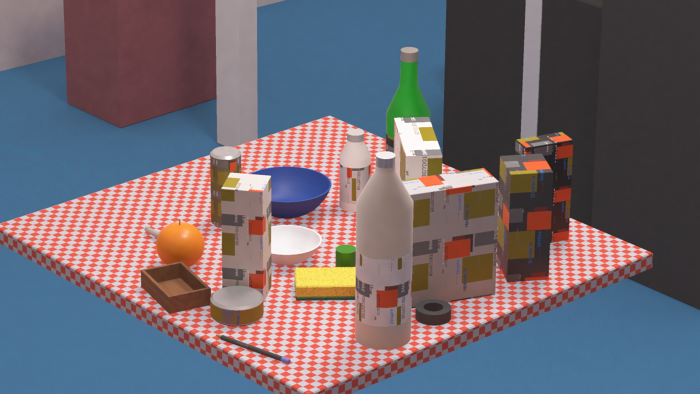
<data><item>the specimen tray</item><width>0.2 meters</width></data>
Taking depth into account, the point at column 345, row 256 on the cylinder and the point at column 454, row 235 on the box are 0.21 meters apart.
